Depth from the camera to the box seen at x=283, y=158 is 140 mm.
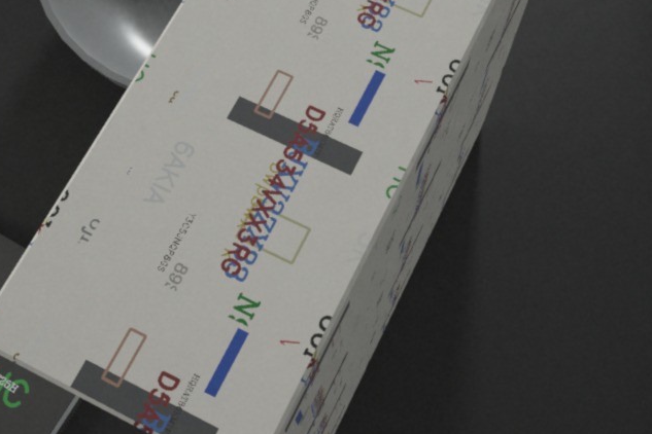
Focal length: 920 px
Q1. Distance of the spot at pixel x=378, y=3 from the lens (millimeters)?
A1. 148 mm

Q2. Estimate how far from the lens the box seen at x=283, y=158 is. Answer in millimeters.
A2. 140 mm

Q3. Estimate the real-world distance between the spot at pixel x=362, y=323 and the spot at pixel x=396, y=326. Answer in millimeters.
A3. 115 mm

